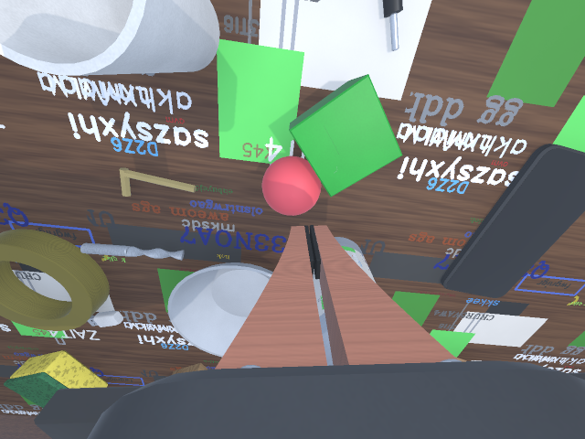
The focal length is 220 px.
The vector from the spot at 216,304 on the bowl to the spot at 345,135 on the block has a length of 217 mm.
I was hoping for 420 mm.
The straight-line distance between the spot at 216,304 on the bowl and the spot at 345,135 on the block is 217 mm.
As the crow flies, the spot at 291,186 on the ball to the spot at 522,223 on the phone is 207 mm.
